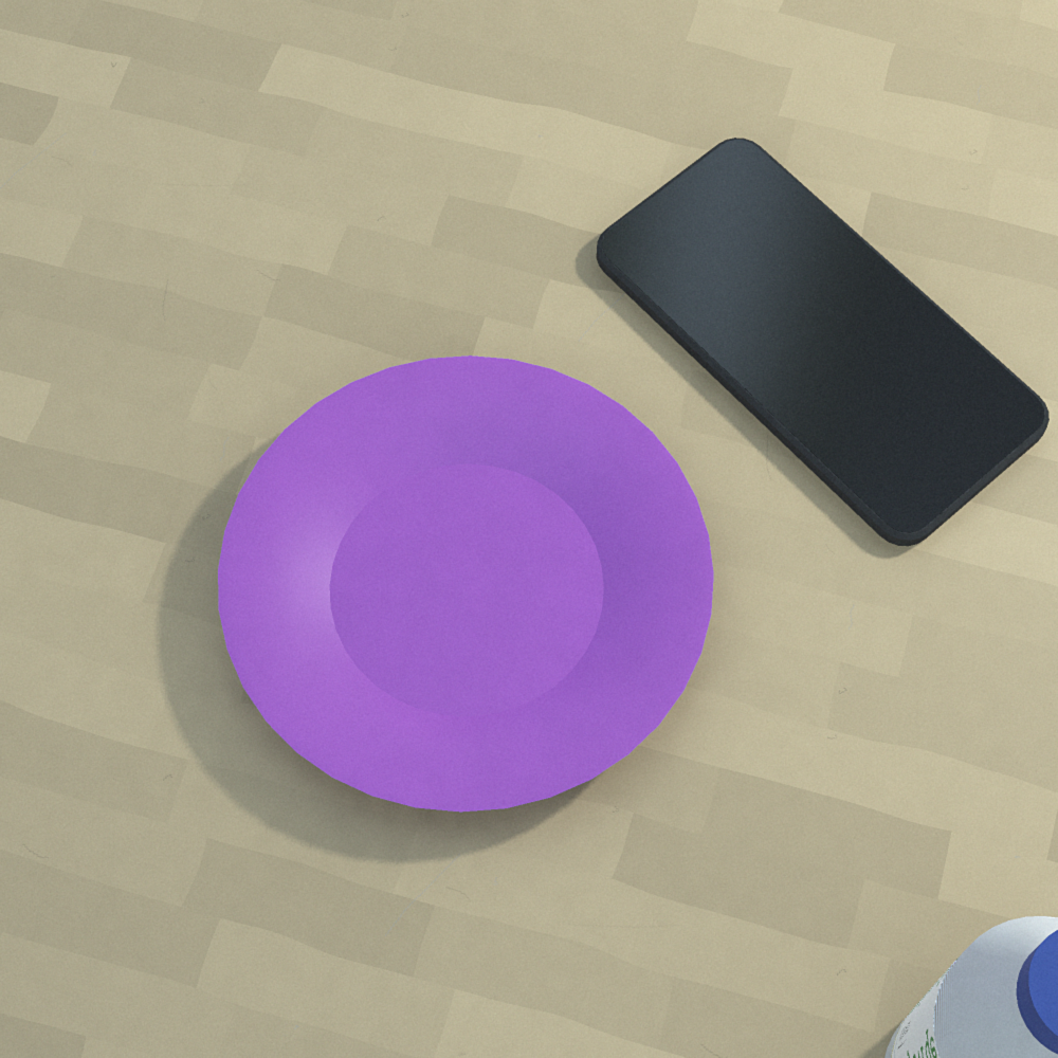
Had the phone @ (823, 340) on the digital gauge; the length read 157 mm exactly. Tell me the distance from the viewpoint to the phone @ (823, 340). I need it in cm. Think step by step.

Real size = 15.7 cm (your figure)
Endpoints: (664, 184), (983, 488)
Size in the image = √((983 - 664)² + (488 - 184)²) = 441 px
Focal length ≈ 2040 px
Distance = focal length × real size / size in the image = 2040 × 15.7 / 441 = 72.6 cm
